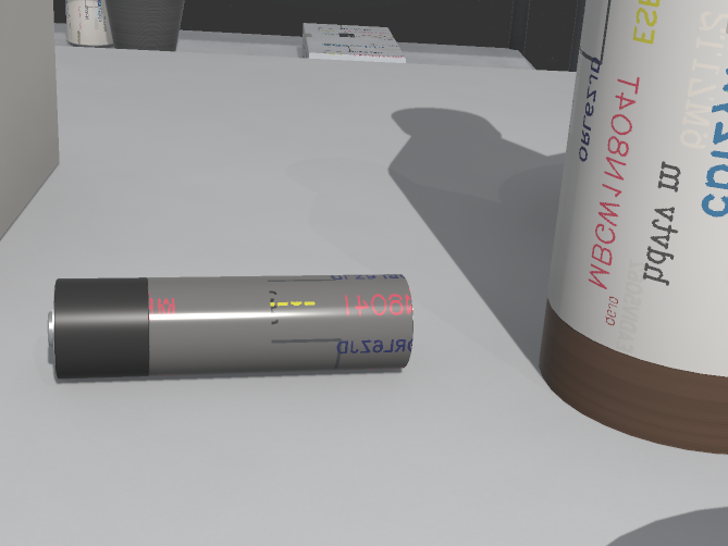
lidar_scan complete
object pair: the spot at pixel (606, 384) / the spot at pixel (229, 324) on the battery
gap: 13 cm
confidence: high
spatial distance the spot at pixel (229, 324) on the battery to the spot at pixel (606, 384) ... 13 cm.
